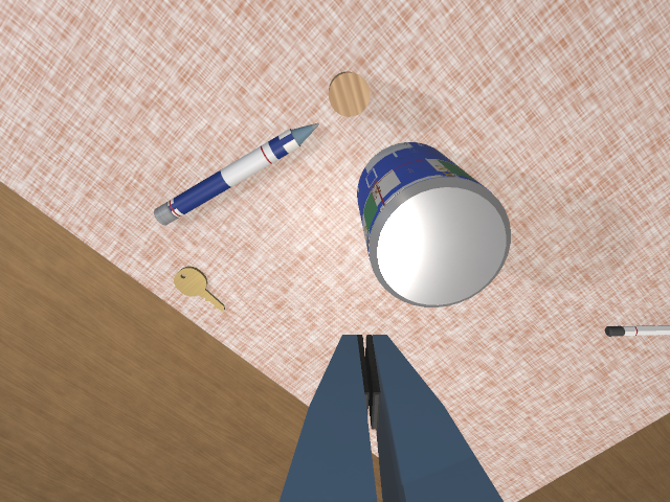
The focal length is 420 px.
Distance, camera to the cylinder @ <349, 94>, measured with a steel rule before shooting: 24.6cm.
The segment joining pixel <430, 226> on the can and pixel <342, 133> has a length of 12.1cm.
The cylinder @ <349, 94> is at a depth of 24.6cm.
